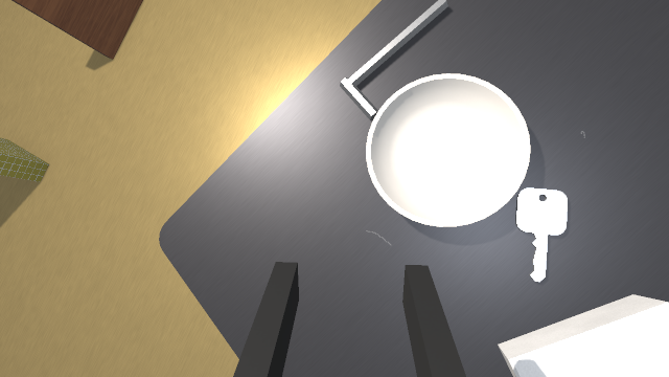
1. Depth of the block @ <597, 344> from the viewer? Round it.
17 cm
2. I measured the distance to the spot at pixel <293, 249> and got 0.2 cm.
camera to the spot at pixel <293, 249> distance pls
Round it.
I think there's been a mix-up: it looks like 24 cm, not 0.2 cm.
